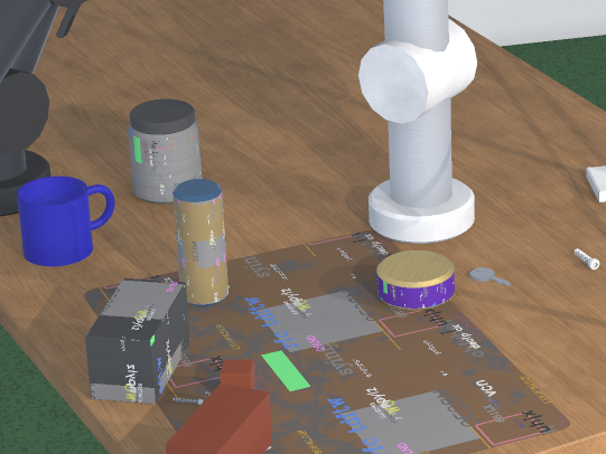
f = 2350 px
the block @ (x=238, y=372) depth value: 2.38 m
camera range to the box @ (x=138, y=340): 2.37 m
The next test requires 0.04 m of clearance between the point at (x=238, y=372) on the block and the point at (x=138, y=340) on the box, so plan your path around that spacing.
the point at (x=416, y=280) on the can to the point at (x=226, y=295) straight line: 0.21 m
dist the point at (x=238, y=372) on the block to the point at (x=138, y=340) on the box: 0.11 m
